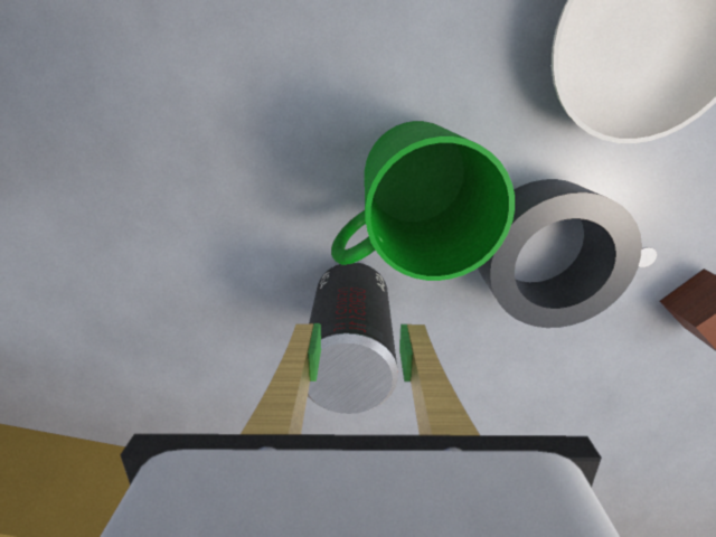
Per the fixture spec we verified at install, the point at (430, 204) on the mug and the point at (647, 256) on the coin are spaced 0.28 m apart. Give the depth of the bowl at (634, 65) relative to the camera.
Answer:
0.396 m from the camera.
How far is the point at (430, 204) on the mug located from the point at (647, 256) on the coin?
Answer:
0.28 m
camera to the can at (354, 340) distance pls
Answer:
Depth: 0.342 m.
